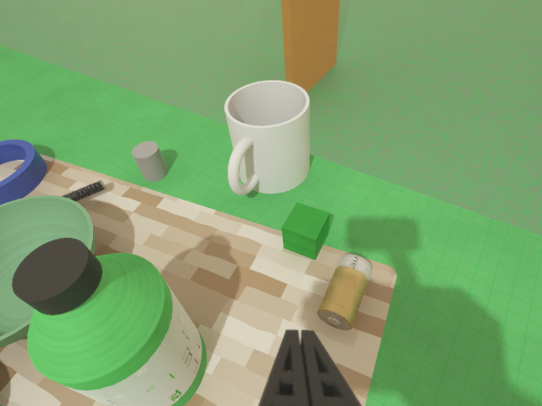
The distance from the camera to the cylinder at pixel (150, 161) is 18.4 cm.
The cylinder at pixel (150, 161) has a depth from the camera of 18.4 cm.
